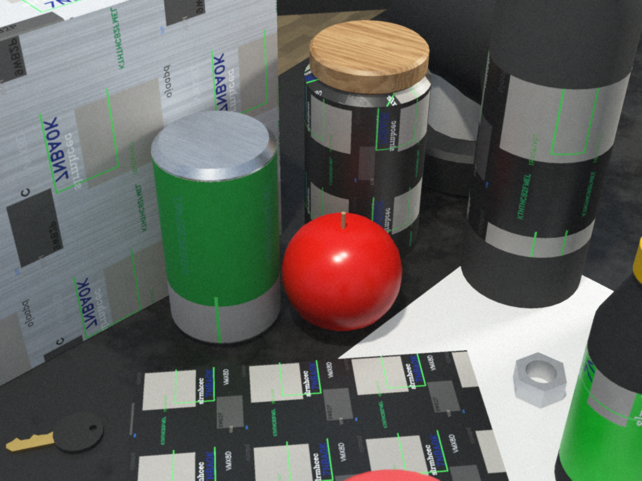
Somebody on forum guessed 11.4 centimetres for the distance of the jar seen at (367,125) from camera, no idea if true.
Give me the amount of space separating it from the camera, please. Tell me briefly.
52 centimetres or so.
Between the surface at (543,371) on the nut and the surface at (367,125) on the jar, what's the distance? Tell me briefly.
It's about 17 centimetres.
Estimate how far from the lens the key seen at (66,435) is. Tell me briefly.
It's roughly 47.3 centimetres from the lens.
